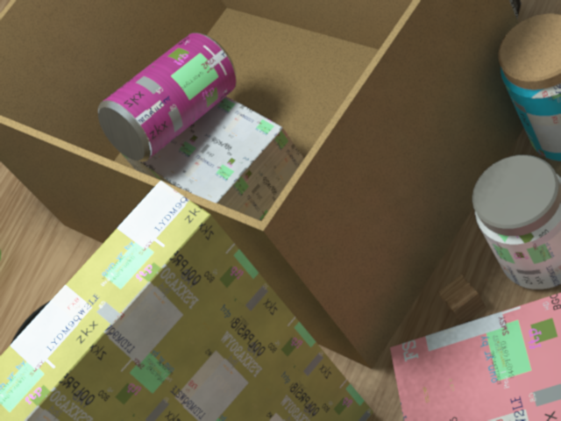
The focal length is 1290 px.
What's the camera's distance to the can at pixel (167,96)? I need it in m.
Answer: ~1.149 m.
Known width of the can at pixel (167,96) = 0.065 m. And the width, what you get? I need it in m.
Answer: 0.065 m.
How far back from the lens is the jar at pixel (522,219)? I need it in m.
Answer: ~0.97 m.
